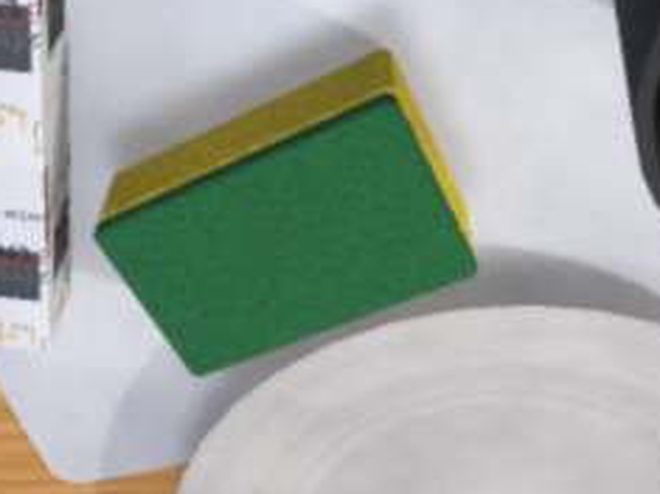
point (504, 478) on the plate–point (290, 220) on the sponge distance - 5.6in
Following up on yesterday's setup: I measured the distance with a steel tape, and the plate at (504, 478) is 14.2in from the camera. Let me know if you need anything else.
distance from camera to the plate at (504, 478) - 14.2in
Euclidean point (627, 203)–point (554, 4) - 2.5in
